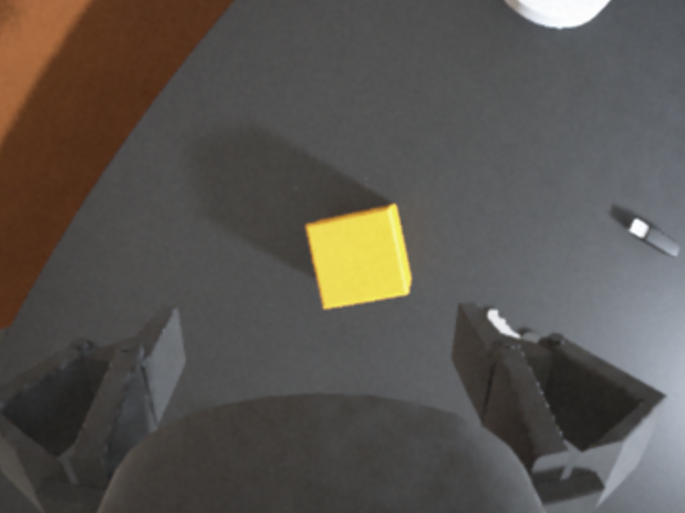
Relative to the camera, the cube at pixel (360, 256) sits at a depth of 26 centimetres.
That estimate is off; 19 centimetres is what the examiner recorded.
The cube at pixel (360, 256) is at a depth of 19 centimetres.
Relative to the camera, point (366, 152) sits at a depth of 22 centimetres.
